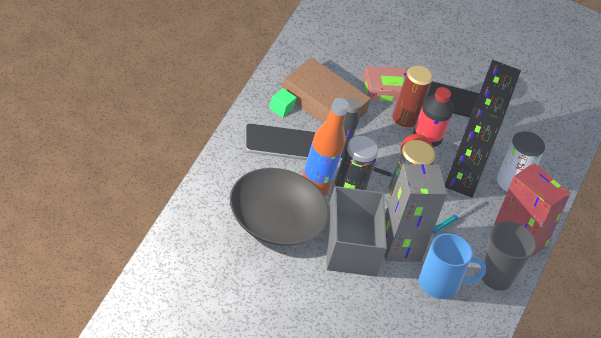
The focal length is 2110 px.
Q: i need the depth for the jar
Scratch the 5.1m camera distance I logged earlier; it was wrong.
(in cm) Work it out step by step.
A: Real size ≈ 6.2 cm
Edge pixels: (342, 158), (373, 168)
Apparent size = √((373 - 342)² + (168 - 158)²) = 33 px
Distance = focal length · real size / apparent size = 2110 · 6.2 / 33 = 396.4 cm
